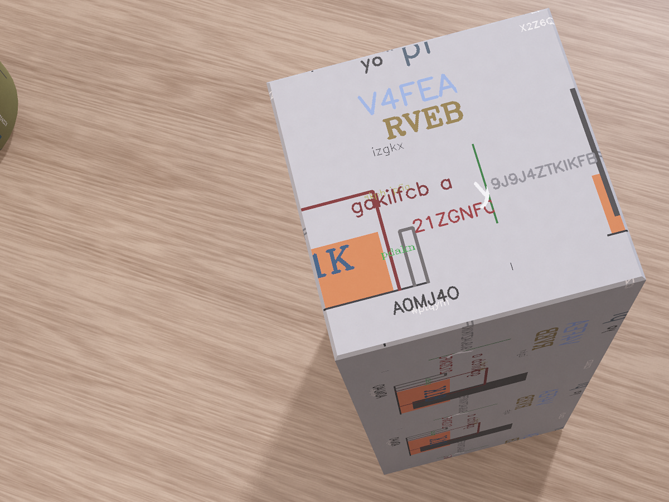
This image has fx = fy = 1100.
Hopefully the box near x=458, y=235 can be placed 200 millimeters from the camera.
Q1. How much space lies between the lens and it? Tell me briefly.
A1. Roughly 243 millimeters.

